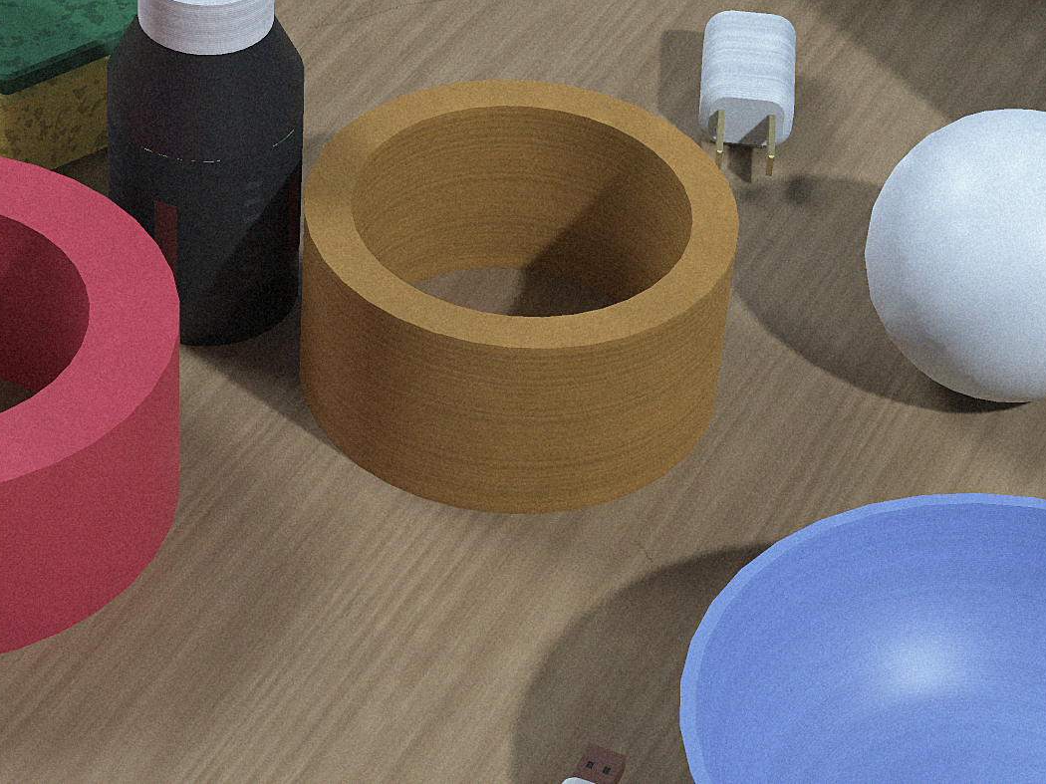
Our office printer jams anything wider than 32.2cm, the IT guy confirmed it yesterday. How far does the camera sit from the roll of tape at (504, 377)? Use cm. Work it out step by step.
True size ≈ 9.4 cm
Endpoints: (301, 290), (728, 303)
Apparent size = √((728 − 301)² + (303 − 290)²) = 427 px
Focal length ≈ 3340 px
Depth = focal length × true size ÷ apparent size = 3340 × 9.4 ÷ 427 = 73.5 cm
